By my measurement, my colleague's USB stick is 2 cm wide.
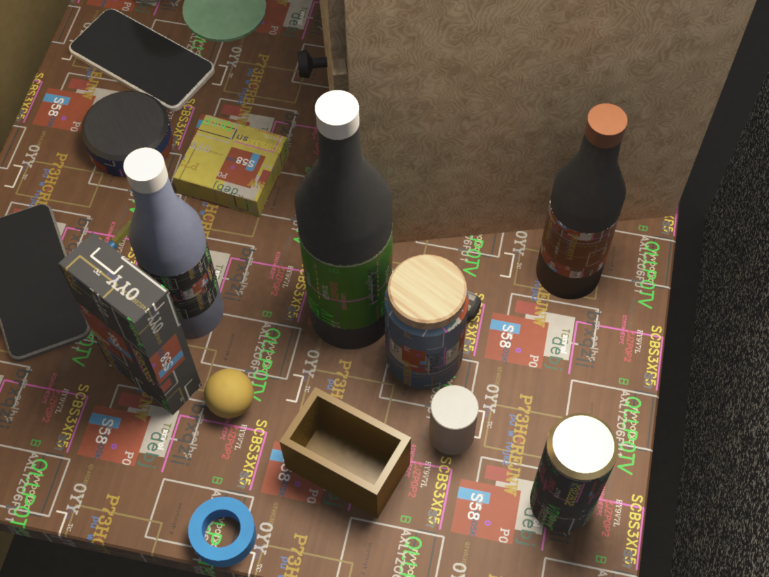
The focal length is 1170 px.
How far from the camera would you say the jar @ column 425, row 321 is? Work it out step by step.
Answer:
Actual size ~ 6.6 cm
Edges: (385, 321), (466, 321)
Size in the image = 466 - 385 = 81 px
Distance from the camera = focal length * actual size / size in the image = 1170 * 6.6 / 81 = 95.3 cm
